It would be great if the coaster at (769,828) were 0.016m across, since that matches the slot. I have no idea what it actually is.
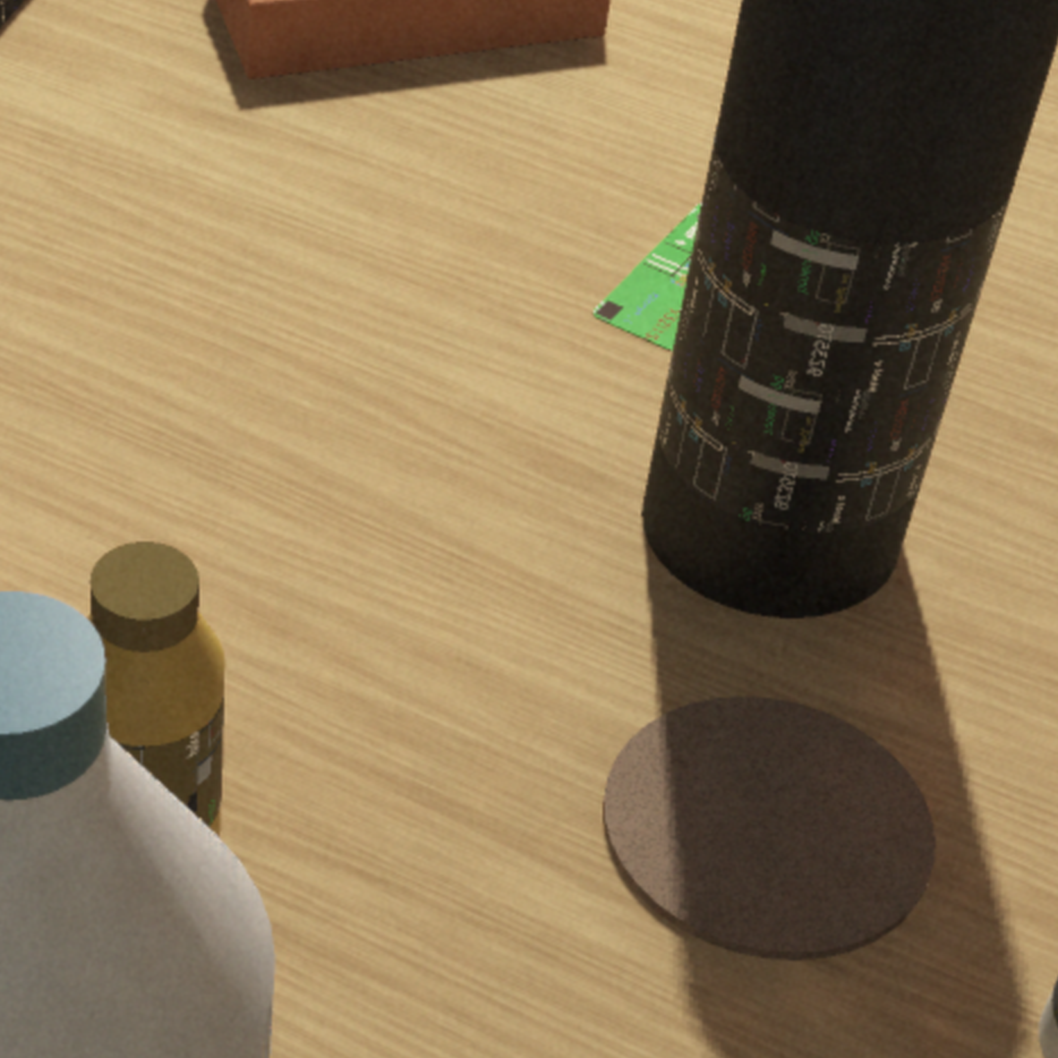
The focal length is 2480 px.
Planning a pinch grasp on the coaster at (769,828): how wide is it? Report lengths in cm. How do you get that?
Depth ≈ 75.7 cm
Edge pixels: (606, 795), (933, 861)
Apparent size = √((933 − 606)² + (861 − 795)²) = 334 px
Physical size = depth × apparent size / focal length = 75.7 × 334 / 2480 = 10.2 cm
